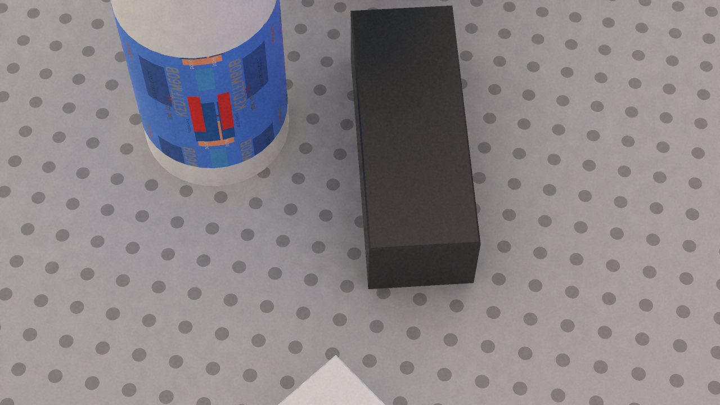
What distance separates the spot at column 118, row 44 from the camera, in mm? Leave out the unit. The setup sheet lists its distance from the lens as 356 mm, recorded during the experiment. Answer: 356
